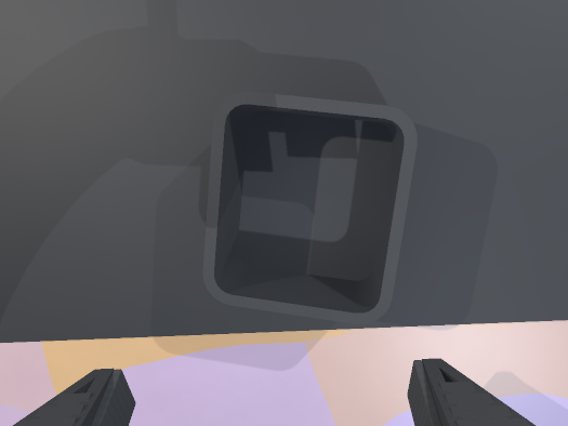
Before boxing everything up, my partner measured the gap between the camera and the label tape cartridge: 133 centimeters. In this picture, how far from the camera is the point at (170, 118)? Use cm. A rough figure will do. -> Its depth is about 24 centimeters.
